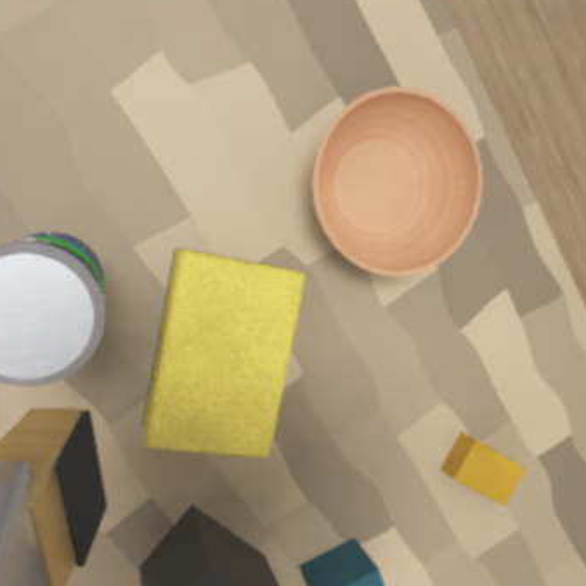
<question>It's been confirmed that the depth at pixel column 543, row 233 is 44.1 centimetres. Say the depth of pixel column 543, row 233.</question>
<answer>44.1 centimetres from the camera.</answer>
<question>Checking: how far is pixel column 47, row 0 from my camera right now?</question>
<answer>The camera is 33.6 centimetres from pixel column 47, row 0.</answer>
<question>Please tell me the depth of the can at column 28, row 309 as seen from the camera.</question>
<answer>The depth is 22.6 centimetres.</answer>
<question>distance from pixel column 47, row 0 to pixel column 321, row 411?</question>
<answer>I get 28.2 centimetres.</answer>
